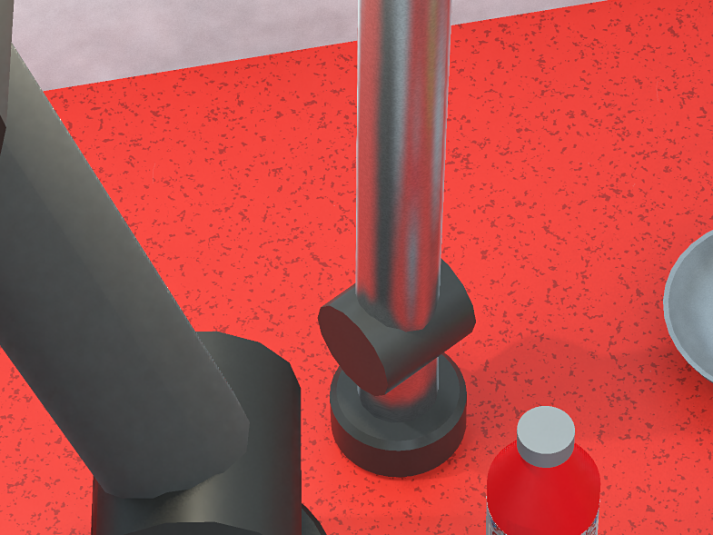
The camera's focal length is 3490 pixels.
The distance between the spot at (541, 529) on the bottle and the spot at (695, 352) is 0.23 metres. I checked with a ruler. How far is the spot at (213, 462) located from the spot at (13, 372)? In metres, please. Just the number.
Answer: 0.3
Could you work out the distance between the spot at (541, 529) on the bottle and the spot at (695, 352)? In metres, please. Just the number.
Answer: 0.23
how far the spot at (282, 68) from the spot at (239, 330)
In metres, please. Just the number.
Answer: 0.2
